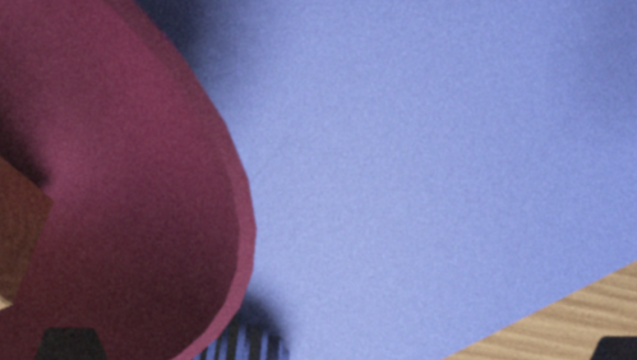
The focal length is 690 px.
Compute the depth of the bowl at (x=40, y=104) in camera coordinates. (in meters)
0.14 m
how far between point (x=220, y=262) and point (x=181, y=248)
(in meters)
0.016 m
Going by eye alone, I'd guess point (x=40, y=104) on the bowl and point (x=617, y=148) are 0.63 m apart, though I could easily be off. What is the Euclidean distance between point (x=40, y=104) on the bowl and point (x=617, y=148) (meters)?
0.122 m
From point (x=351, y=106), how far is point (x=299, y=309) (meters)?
0.072 m
